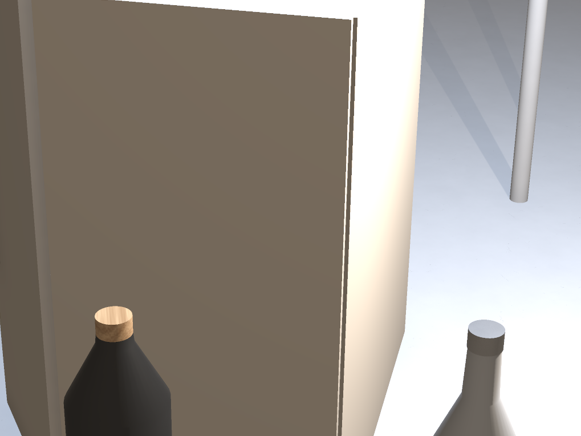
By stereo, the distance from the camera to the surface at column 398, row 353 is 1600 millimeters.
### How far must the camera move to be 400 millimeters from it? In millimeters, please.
1200 millimeters

